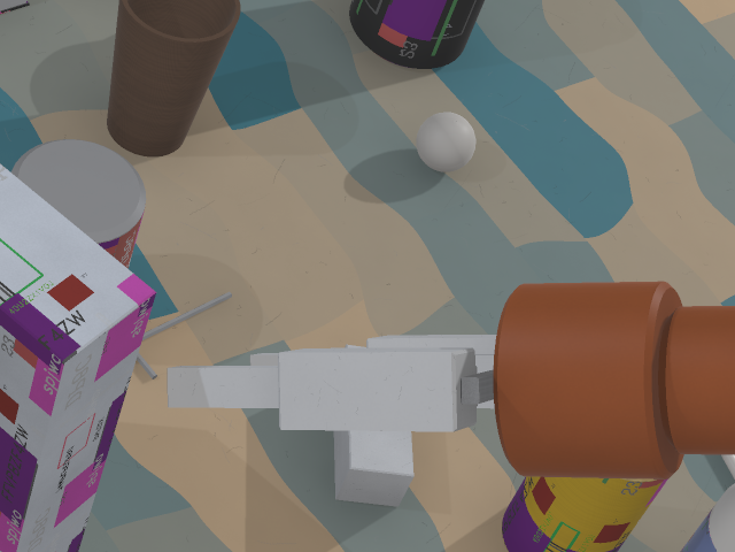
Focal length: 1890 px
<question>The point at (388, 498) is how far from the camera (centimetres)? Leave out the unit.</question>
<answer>107.7</answer>
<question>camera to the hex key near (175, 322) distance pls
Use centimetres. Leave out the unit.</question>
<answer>112.1</answer>
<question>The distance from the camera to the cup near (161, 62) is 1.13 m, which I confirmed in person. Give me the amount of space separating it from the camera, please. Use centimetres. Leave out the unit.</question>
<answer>113</answer>
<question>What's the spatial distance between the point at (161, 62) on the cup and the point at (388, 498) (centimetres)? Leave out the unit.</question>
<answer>29.2</answer>
